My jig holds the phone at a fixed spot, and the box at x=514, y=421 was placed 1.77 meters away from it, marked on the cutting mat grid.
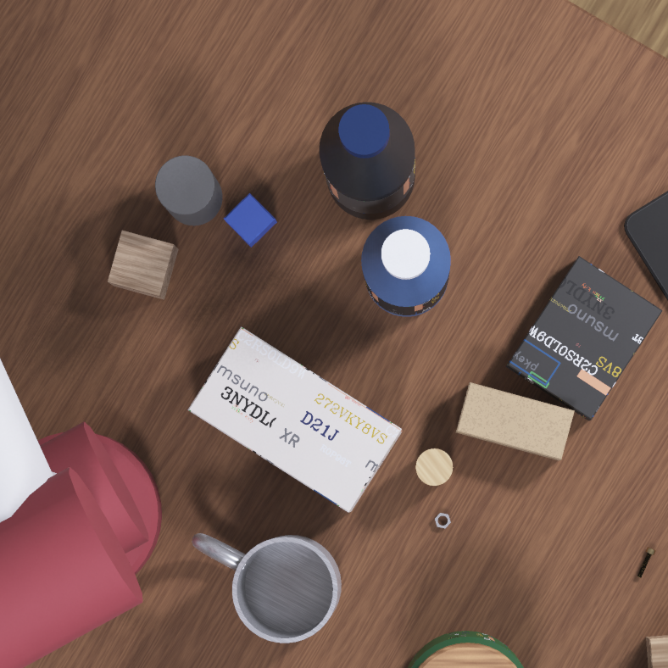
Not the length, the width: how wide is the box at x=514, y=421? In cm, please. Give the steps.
Depth ≈ 177.0 cm (given)
Edges: (508, 446), (521, 397)
Size in pixels = √((521 − 508)² + (446 − 397)²) = 51 px
Focal length ≈ 2680 px
Physical size = depth × size in pixels / focal length = 177.0 × 51 / 2680 = 3.4 cm
